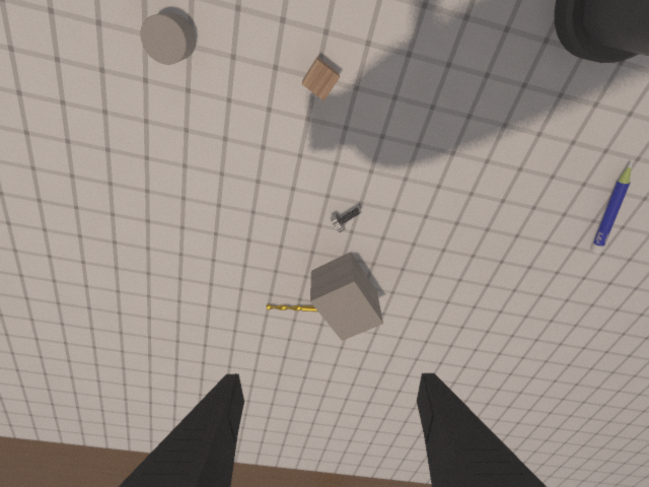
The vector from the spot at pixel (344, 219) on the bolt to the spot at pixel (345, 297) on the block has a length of 7.8 cm.
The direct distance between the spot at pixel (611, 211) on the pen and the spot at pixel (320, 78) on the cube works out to 31.6 cm.
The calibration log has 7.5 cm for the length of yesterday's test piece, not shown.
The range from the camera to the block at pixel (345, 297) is 38.4 cm.
